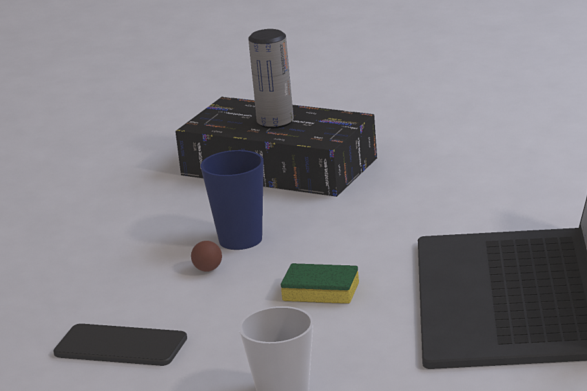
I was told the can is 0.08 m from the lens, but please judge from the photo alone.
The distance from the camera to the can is 2.32 m.
